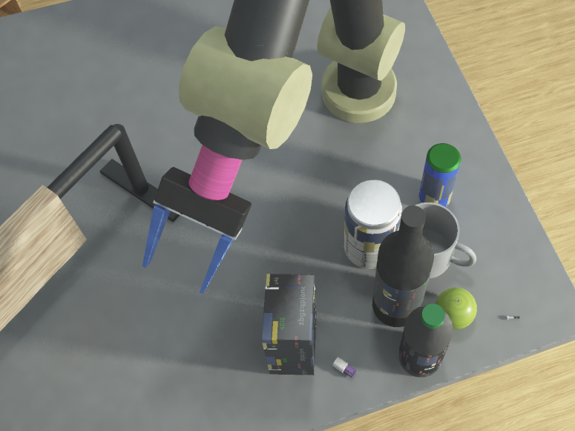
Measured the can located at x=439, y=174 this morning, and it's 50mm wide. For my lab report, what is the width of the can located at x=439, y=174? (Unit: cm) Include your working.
Real size = 5.0 cm (from the question)
No estimate is needed, so the answer is 5.0 cm.
